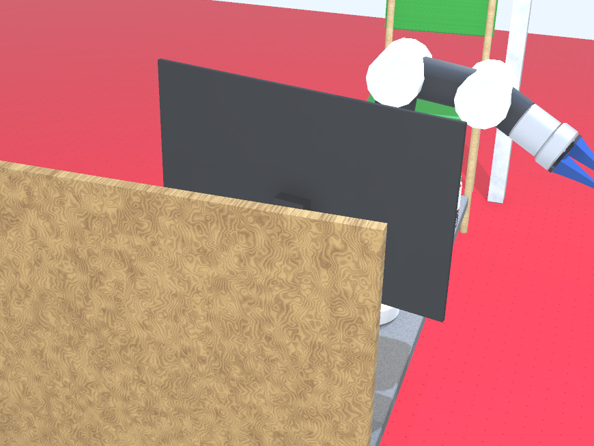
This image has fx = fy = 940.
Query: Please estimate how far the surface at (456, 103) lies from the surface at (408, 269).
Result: 27.9 cm
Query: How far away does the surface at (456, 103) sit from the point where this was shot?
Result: 150.1 cm
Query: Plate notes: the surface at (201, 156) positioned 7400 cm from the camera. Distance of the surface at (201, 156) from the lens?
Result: That 7400 cm doesn't fit this picture. I'd estimate 158.3 cm.
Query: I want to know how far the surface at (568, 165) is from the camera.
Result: 146.3 cm
